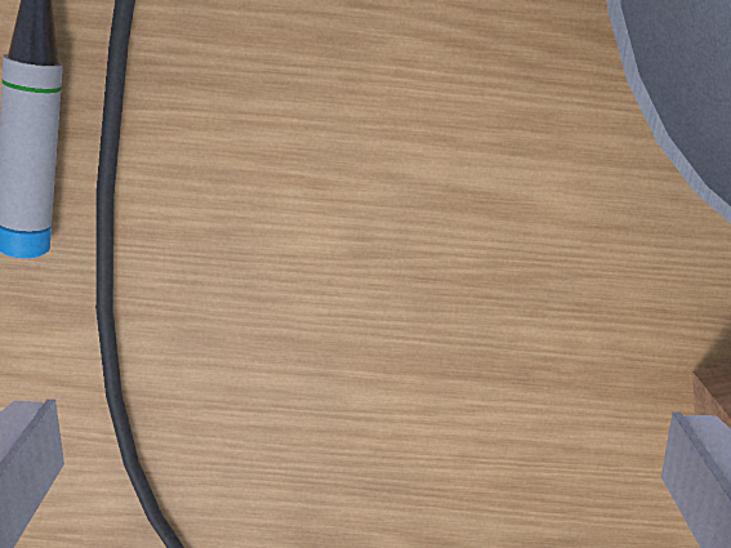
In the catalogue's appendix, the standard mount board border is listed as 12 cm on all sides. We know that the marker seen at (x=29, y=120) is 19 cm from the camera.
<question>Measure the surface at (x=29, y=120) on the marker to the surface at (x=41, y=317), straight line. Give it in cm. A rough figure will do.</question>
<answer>6</answer>
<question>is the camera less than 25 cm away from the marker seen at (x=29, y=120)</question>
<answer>yes</answer>
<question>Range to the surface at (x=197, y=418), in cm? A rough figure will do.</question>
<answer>24</answer>
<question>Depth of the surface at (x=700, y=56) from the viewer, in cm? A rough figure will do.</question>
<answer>18</answer>
